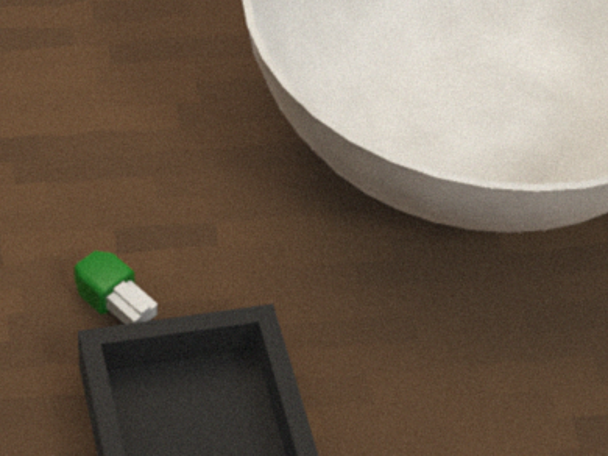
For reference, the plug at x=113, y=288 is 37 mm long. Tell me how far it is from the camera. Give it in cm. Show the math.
Actual span ≈ 3.7 cm (from the question)
Edge pixels: (81, 261), (147, 319)
Apparent span = √((147 - 81)² + (319 - 261)²) = 88 px
Focal length ≈ 1930 px
Distance = focal length · actual span / apparent span = 1930 · 3.7 / 88 = 81.1 cm
